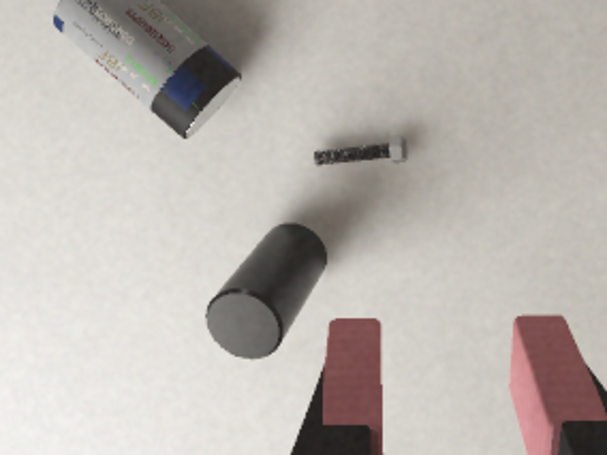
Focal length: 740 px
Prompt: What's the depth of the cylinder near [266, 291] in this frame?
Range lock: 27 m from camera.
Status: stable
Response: Roughly 26.6 cm. The 27 m figure must have the wrong number or unit.

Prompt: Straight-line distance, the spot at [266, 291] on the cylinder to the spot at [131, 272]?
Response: 10.8 cm

